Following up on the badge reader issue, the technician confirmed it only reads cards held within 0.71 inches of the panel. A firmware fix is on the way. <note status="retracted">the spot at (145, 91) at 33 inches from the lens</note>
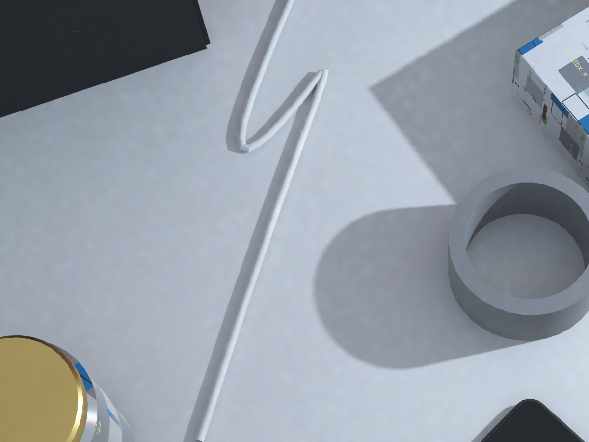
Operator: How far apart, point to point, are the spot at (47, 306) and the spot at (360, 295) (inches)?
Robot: Estimated: 8 inches.
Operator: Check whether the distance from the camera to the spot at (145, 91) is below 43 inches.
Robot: Yes
